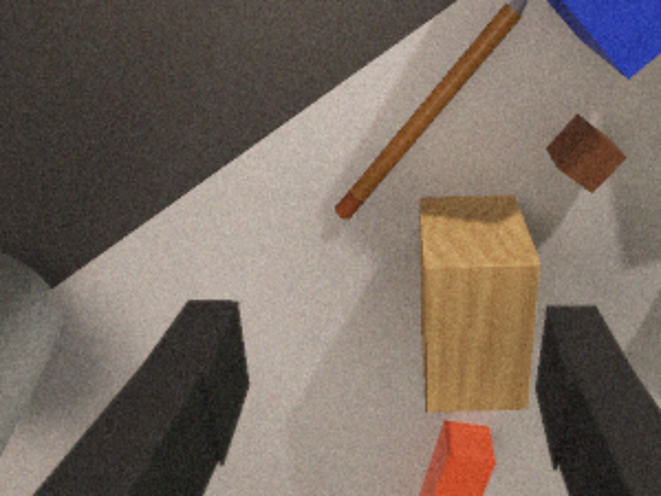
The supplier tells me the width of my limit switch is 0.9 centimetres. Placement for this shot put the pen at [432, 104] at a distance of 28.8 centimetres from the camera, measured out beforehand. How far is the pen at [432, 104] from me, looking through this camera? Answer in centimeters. 28.8 centimetres
